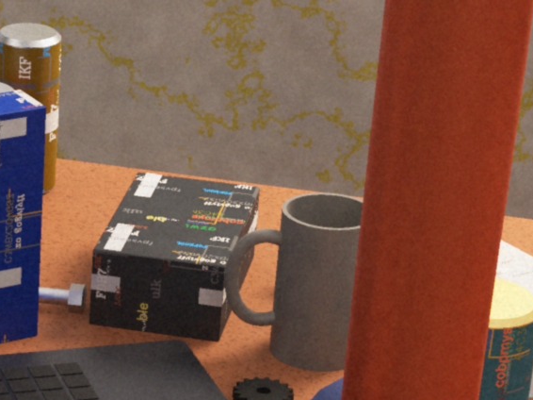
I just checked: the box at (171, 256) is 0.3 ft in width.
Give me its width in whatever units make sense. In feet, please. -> 0.3 ft, going by the figure you gave.
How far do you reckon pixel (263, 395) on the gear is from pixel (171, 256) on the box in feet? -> Straight line: 0.4 ft.
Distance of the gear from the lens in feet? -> Depth: 4.8 ft.
